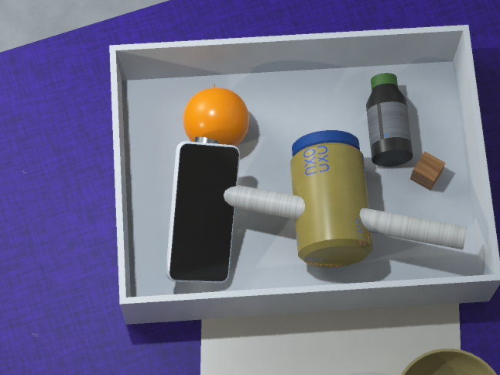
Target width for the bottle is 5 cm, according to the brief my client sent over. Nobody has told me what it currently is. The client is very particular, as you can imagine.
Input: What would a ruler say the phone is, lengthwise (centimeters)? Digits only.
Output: 15
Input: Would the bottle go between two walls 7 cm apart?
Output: yes
